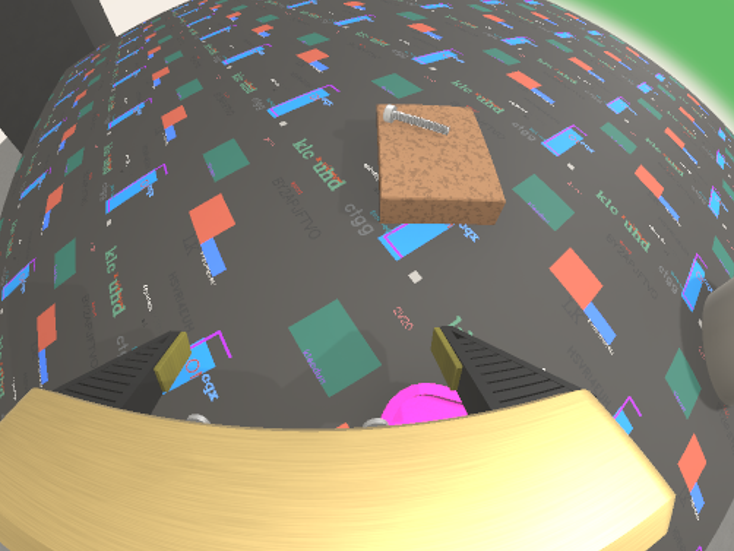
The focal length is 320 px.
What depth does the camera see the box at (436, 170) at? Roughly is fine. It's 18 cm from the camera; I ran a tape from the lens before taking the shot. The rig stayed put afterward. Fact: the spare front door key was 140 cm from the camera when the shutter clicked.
18 cm
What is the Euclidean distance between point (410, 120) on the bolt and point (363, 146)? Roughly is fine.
~5 cm
